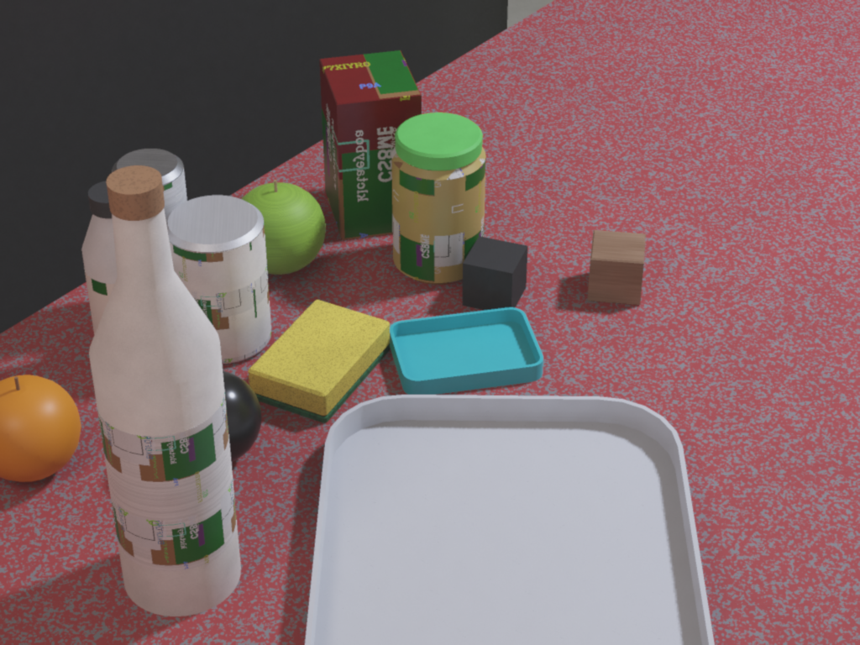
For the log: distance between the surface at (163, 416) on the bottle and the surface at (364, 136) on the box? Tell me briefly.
About 44.7 cm.

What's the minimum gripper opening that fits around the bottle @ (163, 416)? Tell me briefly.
Something like 7.4 cm.

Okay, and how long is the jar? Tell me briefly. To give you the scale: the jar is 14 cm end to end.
From what you told me, 14 cm.

